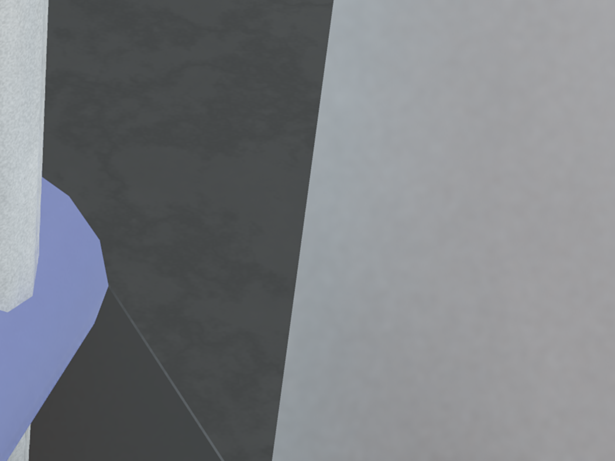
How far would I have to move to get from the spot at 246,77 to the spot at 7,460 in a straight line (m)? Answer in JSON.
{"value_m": 1.98}
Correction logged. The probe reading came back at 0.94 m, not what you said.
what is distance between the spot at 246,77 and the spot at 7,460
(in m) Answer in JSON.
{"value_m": 0.94}
